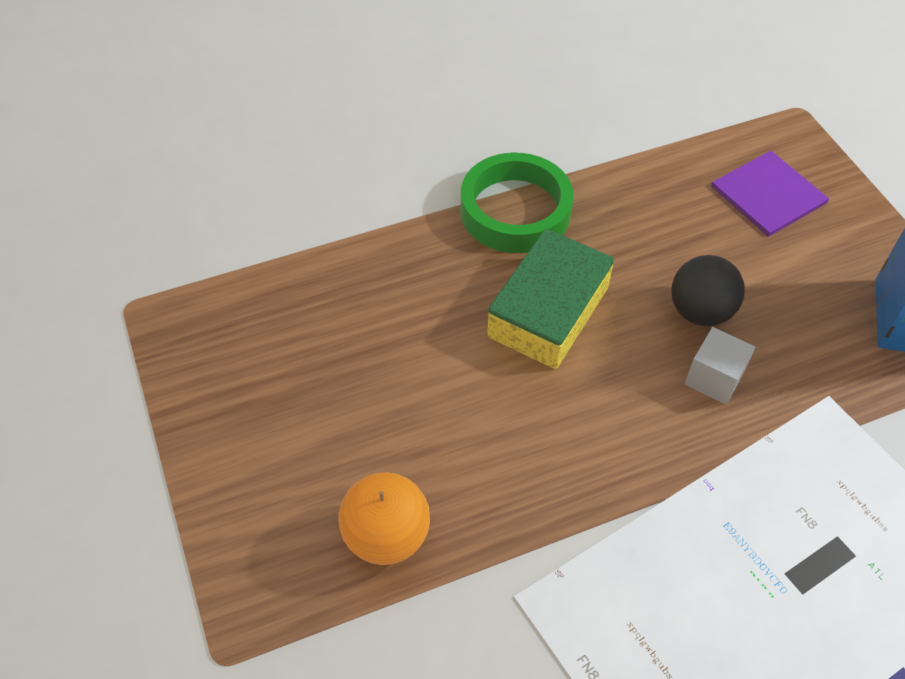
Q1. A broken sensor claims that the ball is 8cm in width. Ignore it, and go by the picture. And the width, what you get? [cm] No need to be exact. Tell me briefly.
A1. Maybe 6cm.

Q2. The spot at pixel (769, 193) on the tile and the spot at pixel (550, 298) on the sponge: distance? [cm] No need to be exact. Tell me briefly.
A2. About 26cm, straight-line.

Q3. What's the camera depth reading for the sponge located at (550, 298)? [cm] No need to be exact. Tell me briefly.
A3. That's 76cm.

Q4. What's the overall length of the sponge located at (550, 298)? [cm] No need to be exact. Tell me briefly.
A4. Looks like 10cm.

